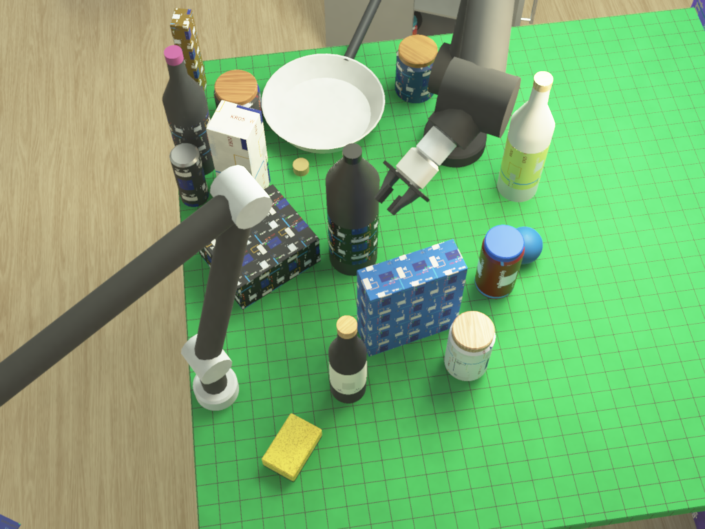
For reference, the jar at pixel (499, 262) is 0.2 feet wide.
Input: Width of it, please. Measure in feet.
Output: 0.2 feet
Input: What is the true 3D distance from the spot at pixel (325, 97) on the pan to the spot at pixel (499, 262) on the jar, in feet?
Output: 1.6 feet
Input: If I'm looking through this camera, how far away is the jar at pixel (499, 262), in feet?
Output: 4.6 feet
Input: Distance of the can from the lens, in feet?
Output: 5 feet
